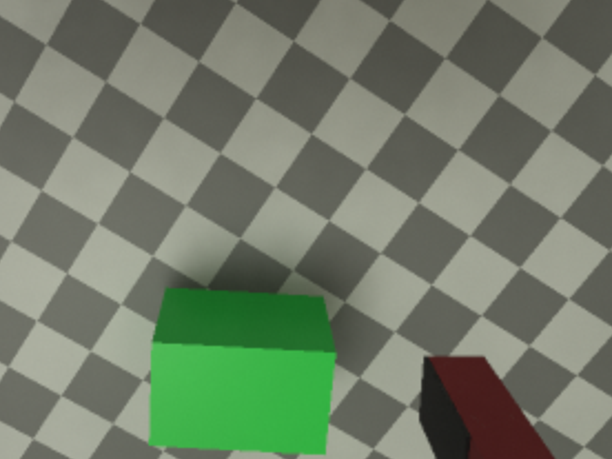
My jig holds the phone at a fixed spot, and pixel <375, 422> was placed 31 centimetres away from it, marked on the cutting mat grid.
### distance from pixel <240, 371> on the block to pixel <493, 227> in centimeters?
Straight line: 10.8 centimetres.

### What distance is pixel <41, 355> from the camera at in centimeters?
Depth: 29 centimetres.

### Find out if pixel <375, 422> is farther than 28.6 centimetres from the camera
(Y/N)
Y

